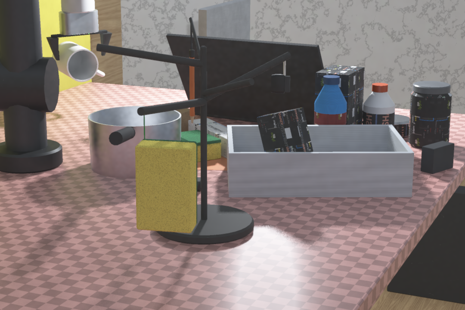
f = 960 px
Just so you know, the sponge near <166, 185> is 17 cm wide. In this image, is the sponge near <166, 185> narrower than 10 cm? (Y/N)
N.
